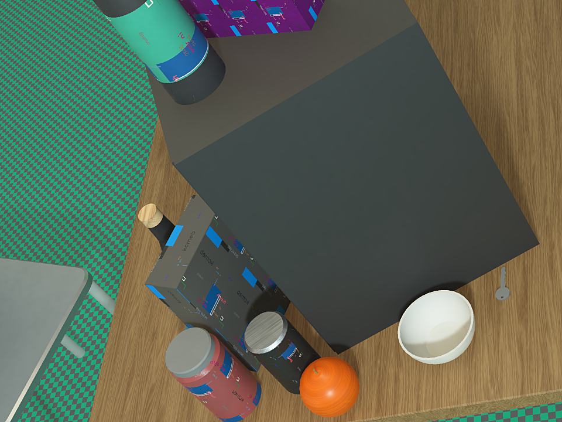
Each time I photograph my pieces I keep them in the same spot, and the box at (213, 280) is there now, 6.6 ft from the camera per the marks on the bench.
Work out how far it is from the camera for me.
6.6 ft

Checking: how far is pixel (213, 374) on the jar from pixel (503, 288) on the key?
1.7 ft

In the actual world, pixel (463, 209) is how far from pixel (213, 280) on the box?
1.5 ft

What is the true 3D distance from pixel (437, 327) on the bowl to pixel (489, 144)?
1.3 ft

